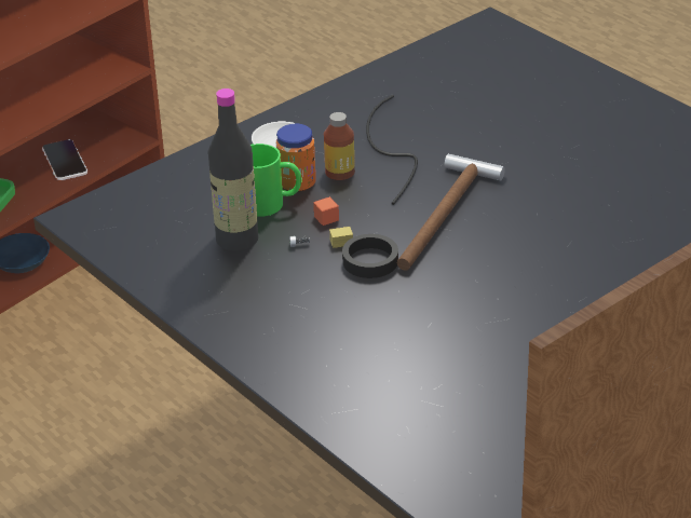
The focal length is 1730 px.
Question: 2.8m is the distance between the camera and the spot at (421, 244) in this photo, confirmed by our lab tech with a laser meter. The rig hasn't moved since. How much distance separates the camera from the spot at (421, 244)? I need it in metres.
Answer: 2.8m

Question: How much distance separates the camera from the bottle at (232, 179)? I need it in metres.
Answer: Approximately 2.75m

